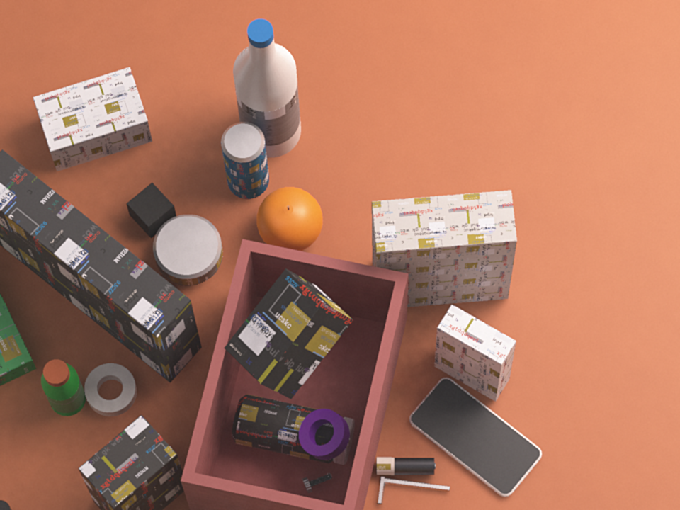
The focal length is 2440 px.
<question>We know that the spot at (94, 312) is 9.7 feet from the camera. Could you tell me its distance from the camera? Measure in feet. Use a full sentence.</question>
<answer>The distance from the camera to the spot at (94, 312) is 9.7 feet.</answer>
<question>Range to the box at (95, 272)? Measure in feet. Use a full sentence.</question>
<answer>The depth at the box at (95, 272) is 9.3 feet.</answer>
